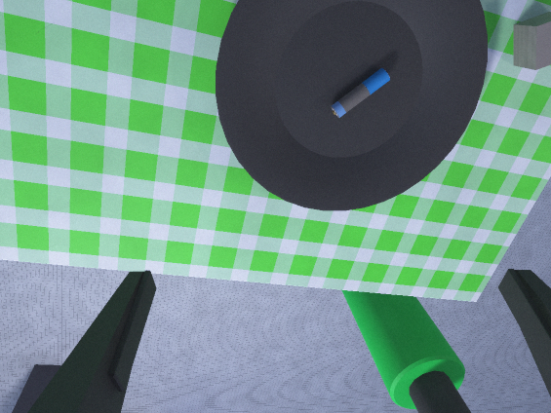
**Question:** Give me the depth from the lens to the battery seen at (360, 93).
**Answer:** 26.4 cm

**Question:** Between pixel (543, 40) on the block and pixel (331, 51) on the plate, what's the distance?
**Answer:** 14.7 cm

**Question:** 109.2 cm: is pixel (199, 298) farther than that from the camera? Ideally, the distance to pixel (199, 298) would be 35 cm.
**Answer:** Yep

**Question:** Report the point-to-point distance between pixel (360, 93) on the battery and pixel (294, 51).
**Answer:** 5.5 cm

